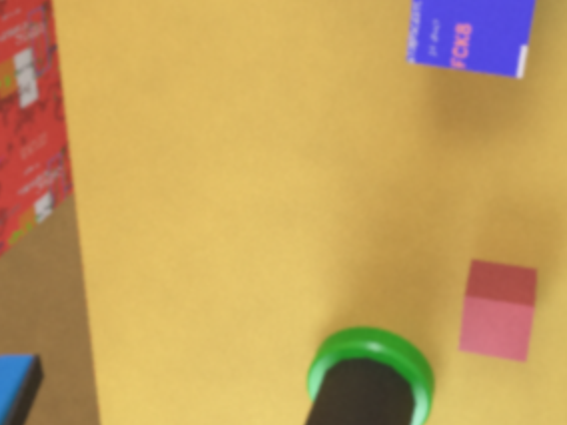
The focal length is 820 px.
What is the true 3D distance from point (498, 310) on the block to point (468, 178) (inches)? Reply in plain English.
A straight line from point (498, 310) on the block to point (468, 178) would be 3.2 inches long.
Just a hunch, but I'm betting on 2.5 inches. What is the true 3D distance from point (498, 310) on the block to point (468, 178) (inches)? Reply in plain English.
The vector from point (498, 310) on the block to point (468, 178) has a length of 3.2 inches.
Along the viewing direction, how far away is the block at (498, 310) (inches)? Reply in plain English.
The distance between the lens and the block at (498, 310) is 18.9 inches.
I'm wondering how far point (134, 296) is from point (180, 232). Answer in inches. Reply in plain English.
Taking depth into account, point (180, 232) and point (134, 296) are 3 inches apart.
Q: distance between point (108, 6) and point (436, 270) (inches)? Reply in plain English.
Point (108, 6) and point (436, 270) are 10.5 inches apart.
